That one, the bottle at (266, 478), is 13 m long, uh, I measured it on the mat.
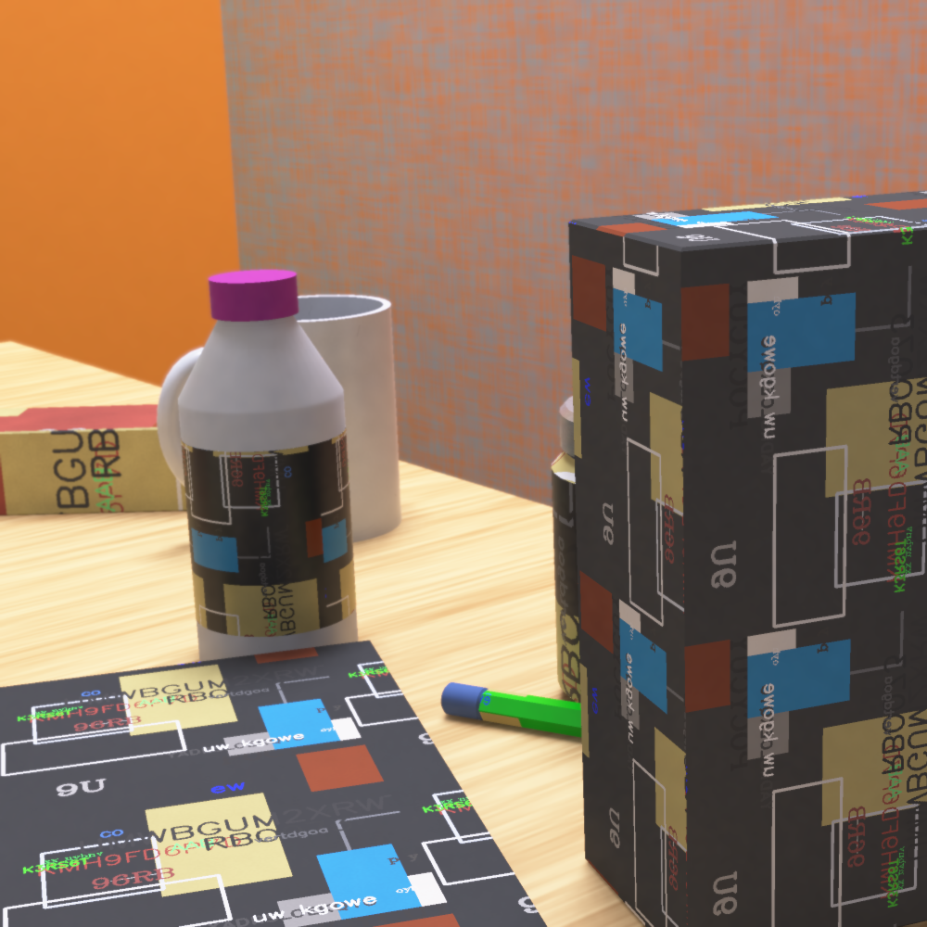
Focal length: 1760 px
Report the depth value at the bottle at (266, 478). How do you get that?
13 m can't be right, so I'll go by the picture.
Actual span ≈ 13.0 cm
Opposite edges: (251, 271), (279, 651)
Span in pixels = √((279 - 251)² + (651 - 271)²) = 381 px
Depth = focal length × actual span / span in pixels = 1760 × 13.0 / 381 = 60.1 cm
